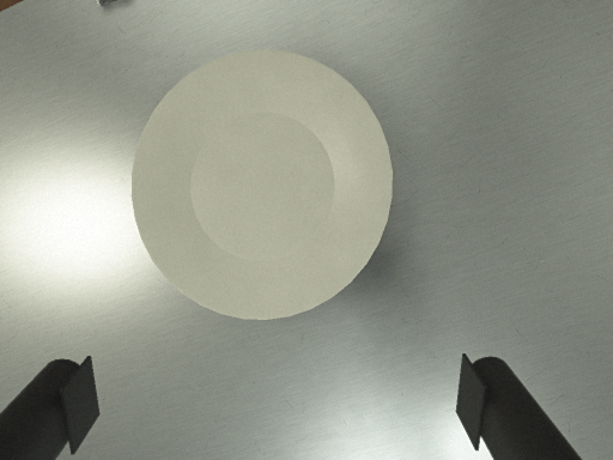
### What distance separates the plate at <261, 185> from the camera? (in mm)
402 millimetres

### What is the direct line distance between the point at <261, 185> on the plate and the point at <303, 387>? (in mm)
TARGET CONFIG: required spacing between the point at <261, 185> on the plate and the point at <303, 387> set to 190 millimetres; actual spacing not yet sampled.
187 millimetres

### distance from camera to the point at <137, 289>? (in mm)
427 millimetres

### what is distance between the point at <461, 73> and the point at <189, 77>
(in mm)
238 millimetres

